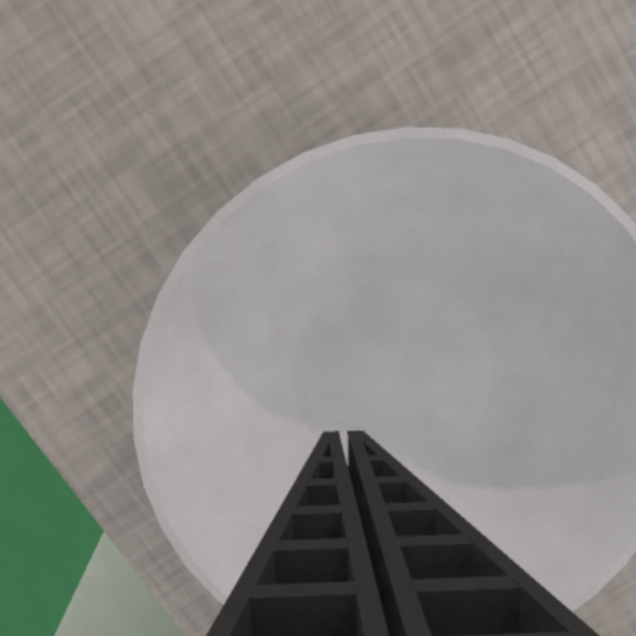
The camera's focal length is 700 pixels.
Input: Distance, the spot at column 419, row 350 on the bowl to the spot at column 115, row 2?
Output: About 16 cm
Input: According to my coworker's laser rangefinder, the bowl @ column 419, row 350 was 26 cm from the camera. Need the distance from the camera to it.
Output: 26 cm
